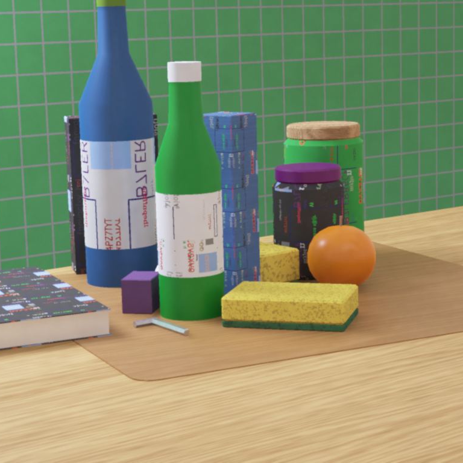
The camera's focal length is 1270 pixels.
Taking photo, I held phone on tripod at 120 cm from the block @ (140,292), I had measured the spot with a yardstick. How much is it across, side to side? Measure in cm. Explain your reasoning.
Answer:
Depth ≈ 120.0 cm (your figure)
Edge pixels: (122, 292), (159, 292)
Size in the image = 159 - 122 = 37 px
Actual size = depth · size in the image / focal length = 120.0 · 37 / 1270 = 3.5 cm
